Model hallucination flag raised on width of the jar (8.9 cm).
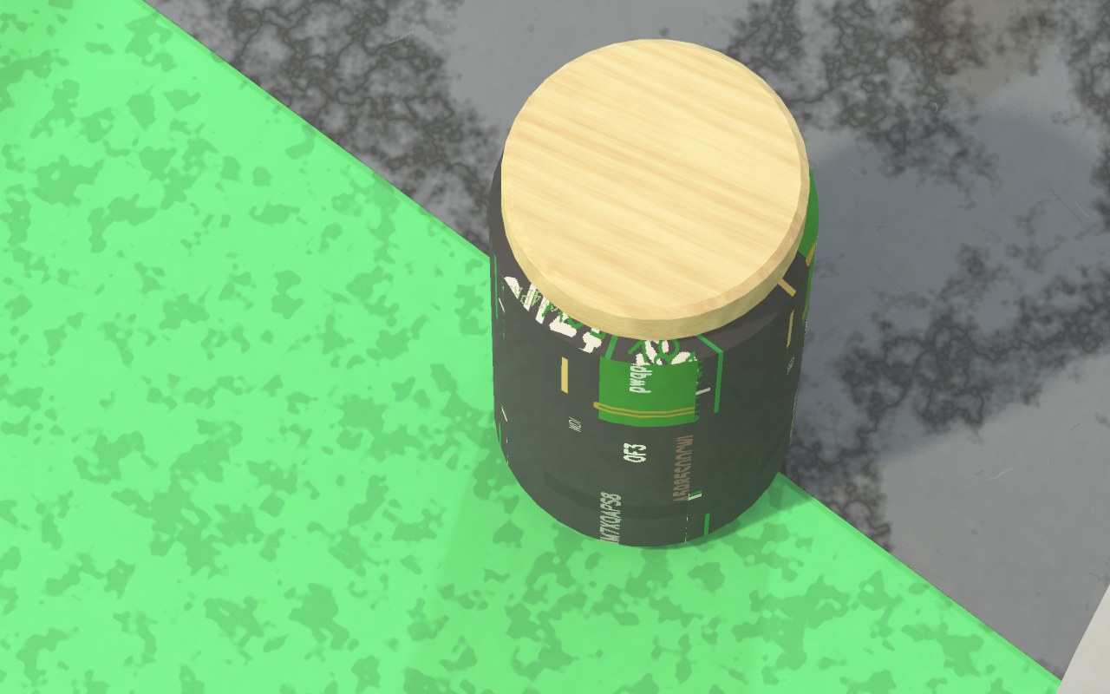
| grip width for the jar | 7 cm |
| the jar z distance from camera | 103 cm |
